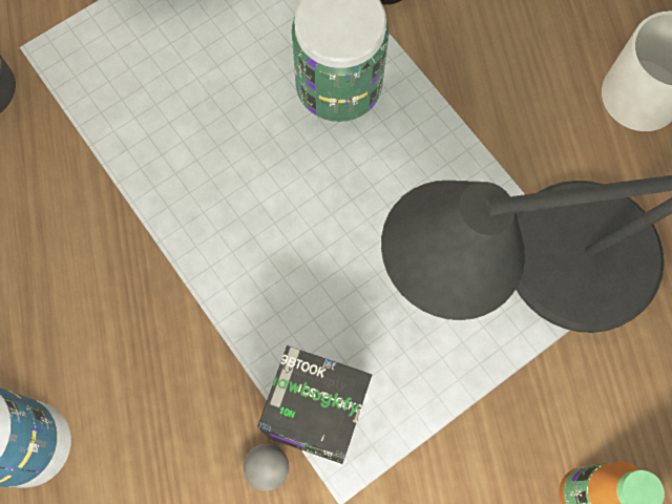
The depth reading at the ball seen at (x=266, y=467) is 71.5 centimetres.
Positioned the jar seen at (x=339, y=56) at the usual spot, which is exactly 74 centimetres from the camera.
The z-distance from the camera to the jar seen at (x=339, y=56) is 74 centimetres.
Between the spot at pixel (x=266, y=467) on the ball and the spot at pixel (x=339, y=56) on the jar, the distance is 36.3 centimetres.
